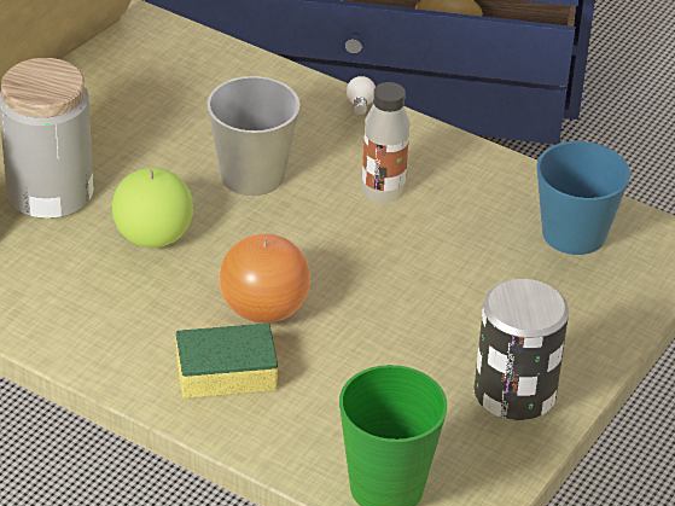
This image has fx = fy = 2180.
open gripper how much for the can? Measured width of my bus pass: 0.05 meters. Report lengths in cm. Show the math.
Distance from the camera ≈ 189.1 cm
Opposite edges: (478, 344), (562, 354)
Size in the image = √((562 − 478)² + (354 − 344)²) = 85 px
Physical size = distance from the camera × size in the image ÷ focal length = 189.1 × 85 ÷ 2180 = 7.4 cm
